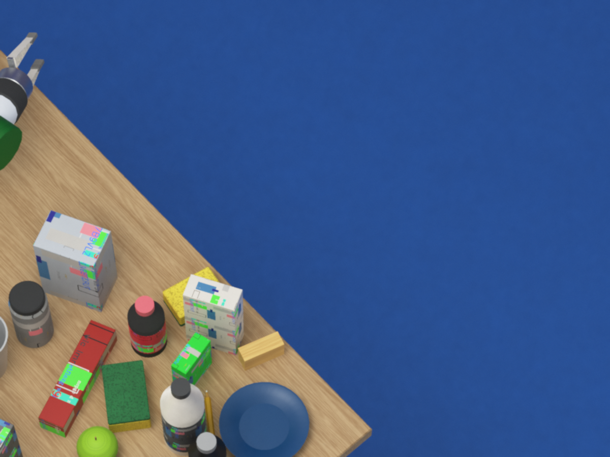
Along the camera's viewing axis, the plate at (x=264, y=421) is 3.22 meters out.
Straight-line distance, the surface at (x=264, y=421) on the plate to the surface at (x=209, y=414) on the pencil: 0.09 meters.
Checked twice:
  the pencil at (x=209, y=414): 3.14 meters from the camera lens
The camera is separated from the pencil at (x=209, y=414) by 3.14 meters.
